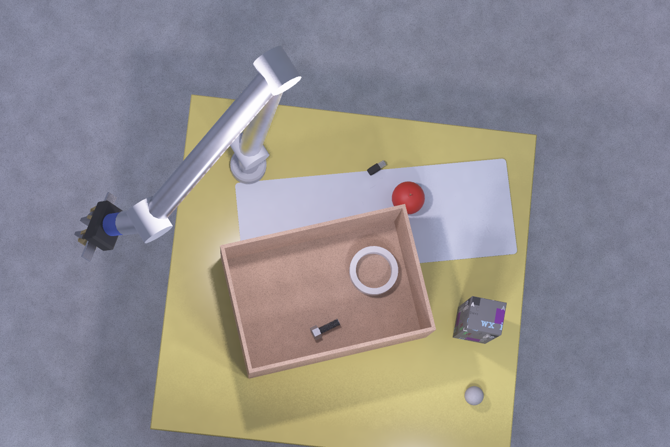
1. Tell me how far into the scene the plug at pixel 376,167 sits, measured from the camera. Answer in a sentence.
Seen from the camera, the plug at pixel 376,167 lies at a depth of 3.34 m.
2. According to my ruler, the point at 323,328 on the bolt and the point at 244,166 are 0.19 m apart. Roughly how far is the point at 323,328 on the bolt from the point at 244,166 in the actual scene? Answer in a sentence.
The direct distance between the point at 323,328 on the bolt and the point at 244,166 works out to 0.19 m.
